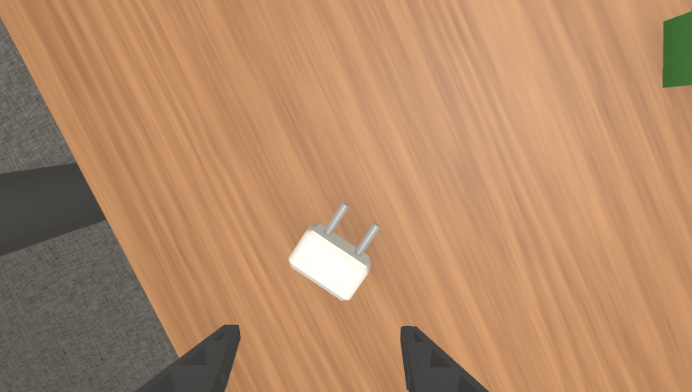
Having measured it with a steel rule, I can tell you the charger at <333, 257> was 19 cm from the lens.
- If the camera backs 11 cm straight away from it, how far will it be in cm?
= 30
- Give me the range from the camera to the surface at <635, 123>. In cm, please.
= 18.1
